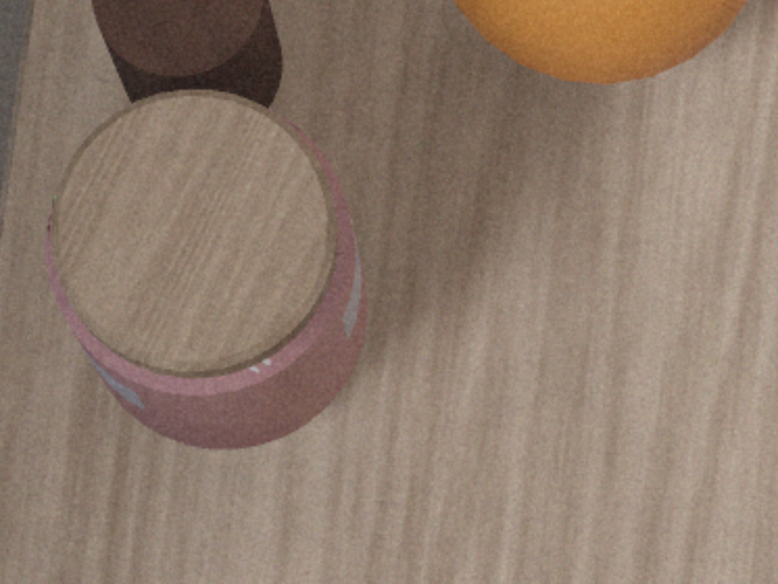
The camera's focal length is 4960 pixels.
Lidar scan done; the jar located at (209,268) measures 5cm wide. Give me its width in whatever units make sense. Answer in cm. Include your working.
Actual size = 5.0 cm (your figure)
So the width is 5.0 cm.
